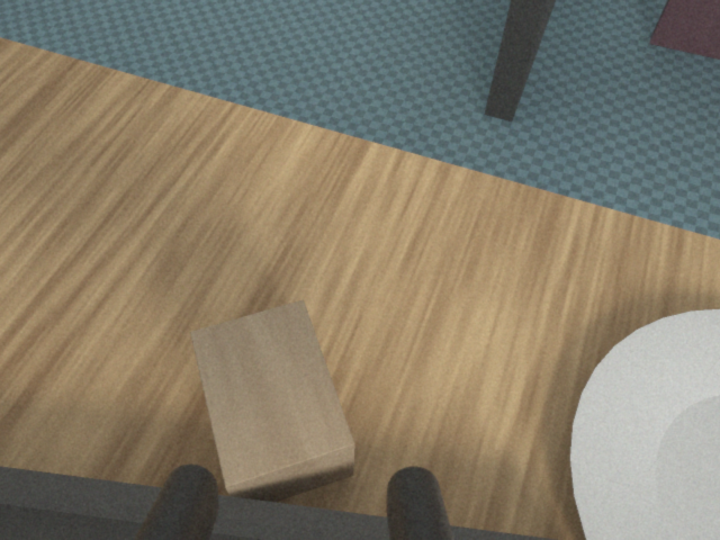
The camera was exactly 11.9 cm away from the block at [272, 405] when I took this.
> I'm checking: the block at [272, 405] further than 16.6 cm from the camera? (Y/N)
N
